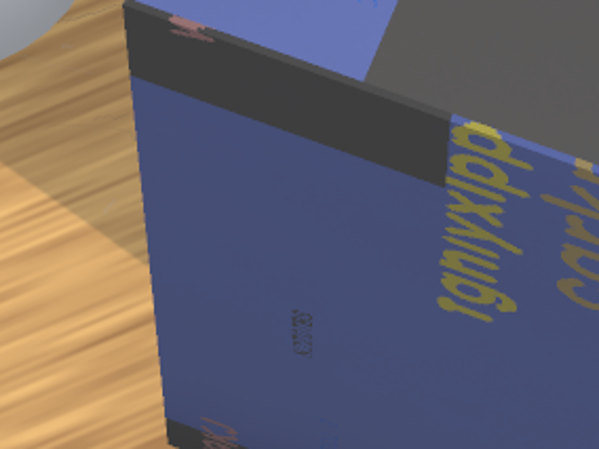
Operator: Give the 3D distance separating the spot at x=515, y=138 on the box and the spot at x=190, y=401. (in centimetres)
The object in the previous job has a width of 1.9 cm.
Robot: 15.8
